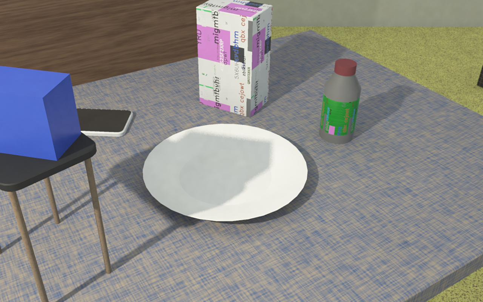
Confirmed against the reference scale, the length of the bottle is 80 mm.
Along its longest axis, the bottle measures 80 mm.
